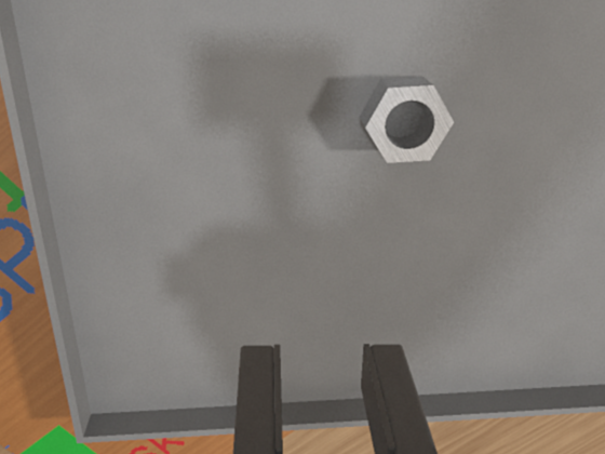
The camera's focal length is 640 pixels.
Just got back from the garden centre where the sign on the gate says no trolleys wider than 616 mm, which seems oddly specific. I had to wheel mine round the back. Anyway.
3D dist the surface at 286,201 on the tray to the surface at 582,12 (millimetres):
119
